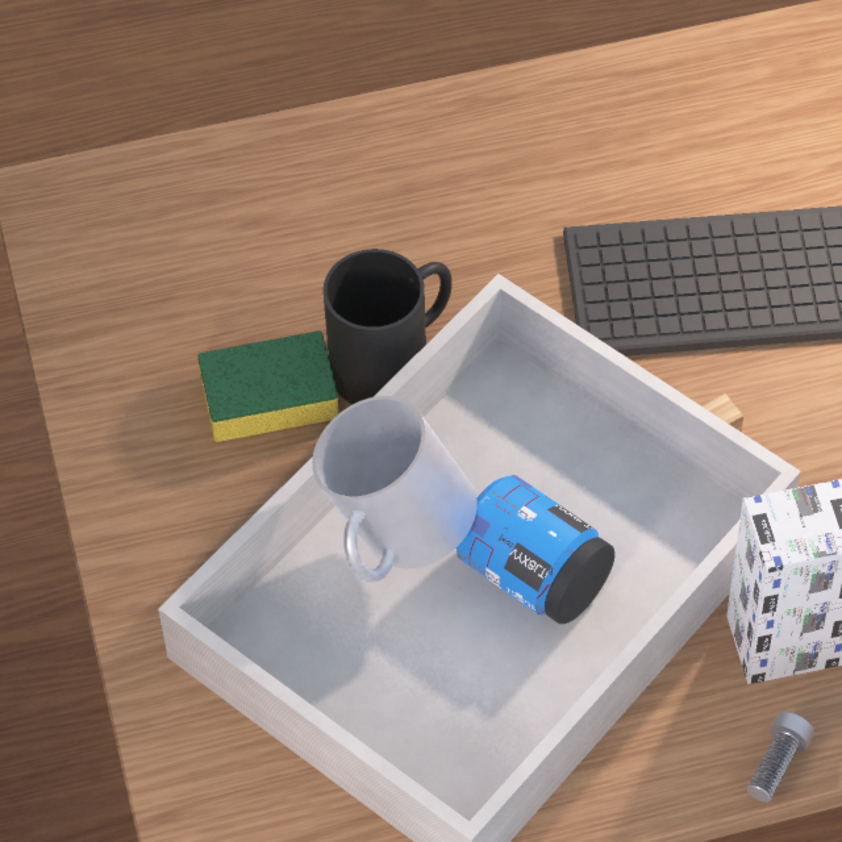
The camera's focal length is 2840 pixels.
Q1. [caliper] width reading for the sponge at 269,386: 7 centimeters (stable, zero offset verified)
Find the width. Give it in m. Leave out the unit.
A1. 0.07

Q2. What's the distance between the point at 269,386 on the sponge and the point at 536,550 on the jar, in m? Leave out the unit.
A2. 0.27

